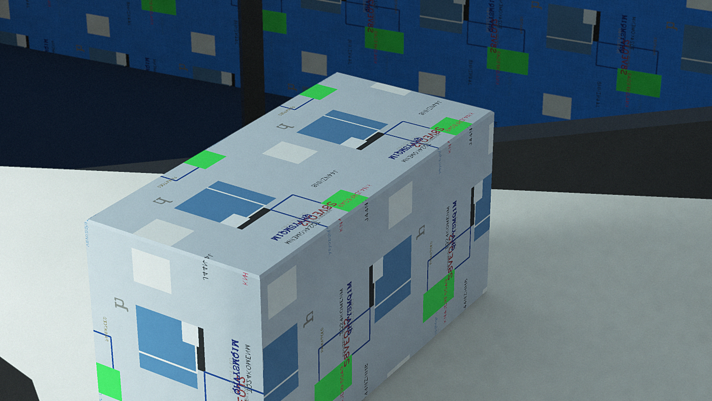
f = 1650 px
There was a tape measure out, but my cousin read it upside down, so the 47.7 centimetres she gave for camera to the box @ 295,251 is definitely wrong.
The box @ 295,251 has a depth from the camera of 45.9 centimetres.
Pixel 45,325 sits 55.7 centimetres from the camera.
